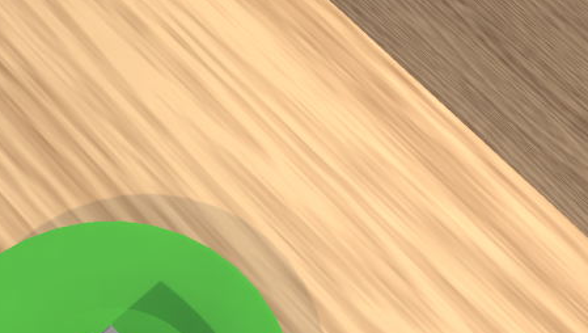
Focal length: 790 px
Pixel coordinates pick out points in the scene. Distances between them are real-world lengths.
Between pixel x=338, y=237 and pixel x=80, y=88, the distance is 0.161 meters.
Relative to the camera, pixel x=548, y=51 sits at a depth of 1.304 meters.
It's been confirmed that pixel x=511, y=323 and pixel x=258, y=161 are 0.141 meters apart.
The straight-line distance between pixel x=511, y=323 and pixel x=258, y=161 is 0.141 meters.
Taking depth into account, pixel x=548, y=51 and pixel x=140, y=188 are 0.949 meters apart.
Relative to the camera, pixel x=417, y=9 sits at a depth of 1.199 meters.
